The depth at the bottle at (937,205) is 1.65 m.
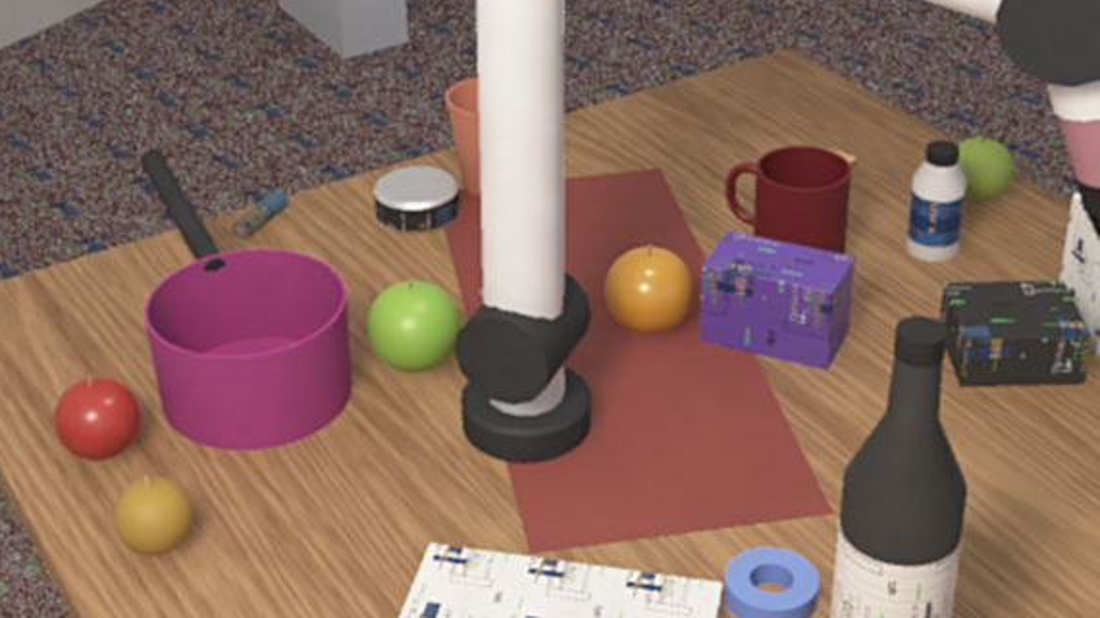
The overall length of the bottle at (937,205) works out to 0.12 m.
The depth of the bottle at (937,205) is 1.65 m.
